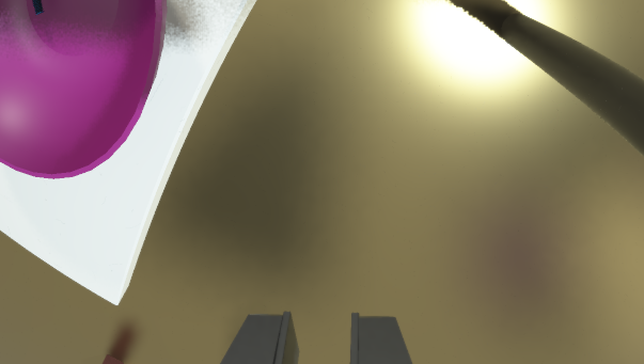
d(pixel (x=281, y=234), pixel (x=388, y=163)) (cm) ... 42.6
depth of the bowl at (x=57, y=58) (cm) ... 20.7
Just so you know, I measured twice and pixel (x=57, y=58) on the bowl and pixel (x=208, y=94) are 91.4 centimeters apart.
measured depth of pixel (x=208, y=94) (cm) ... 109.3
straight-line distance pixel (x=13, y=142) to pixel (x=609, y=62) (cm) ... 71.4
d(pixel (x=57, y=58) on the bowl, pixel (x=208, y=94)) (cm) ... 91.4
